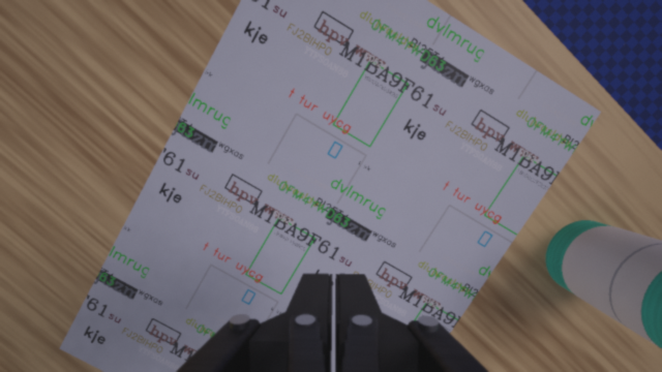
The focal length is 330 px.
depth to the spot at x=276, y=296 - 20.7 cm
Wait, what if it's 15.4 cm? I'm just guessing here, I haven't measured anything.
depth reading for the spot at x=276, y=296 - 20.7 cm
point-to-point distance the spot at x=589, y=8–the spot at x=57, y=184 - 124.8 cm
